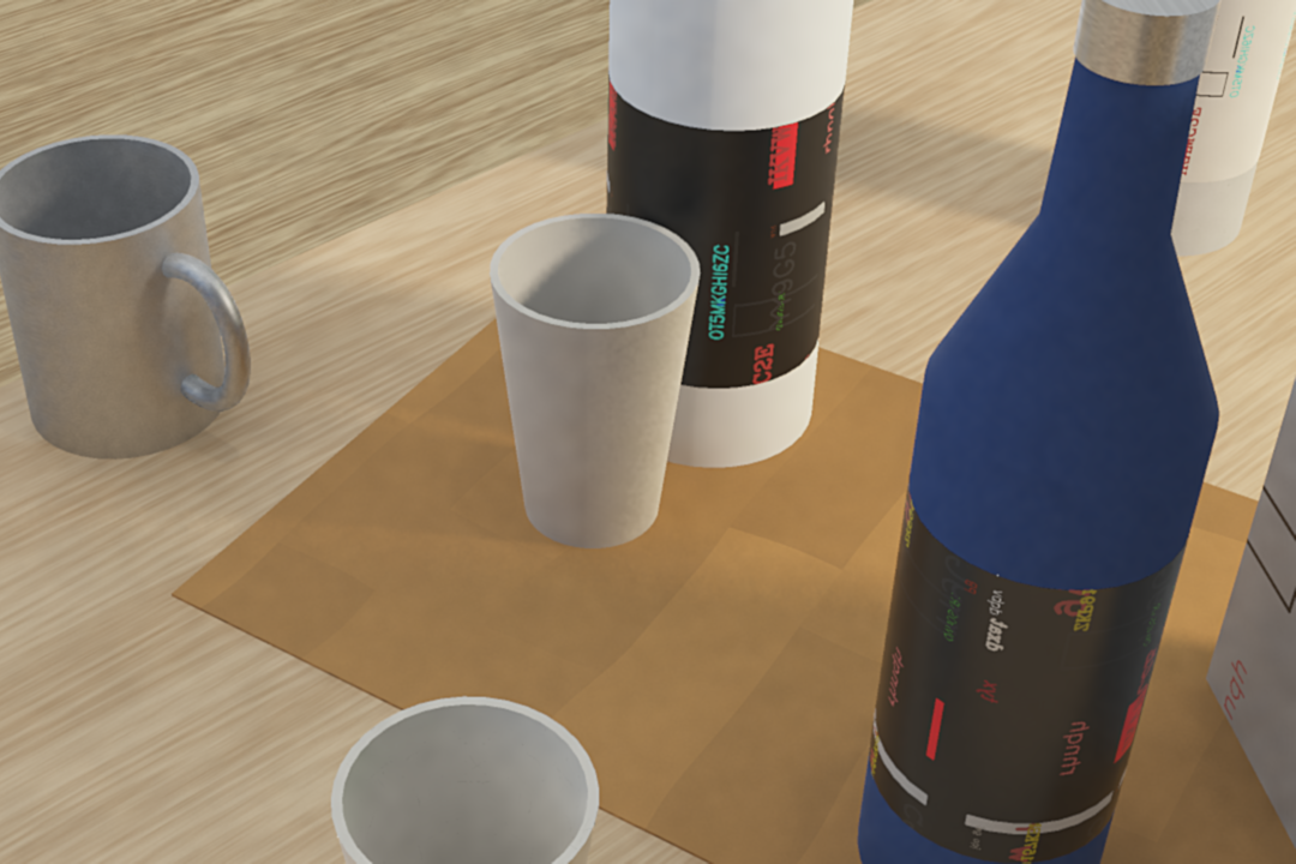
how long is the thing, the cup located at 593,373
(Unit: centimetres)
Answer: 12.6 cm
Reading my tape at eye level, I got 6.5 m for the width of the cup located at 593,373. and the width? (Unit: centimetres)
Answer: I think there's been a mix-up: it looks like 6.5 cm, not 6.5 m.
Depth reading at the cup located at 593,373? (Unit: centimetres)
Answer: 67.1 cm
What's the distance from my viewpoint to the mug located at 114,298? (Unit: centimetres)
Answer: 73.6 cm
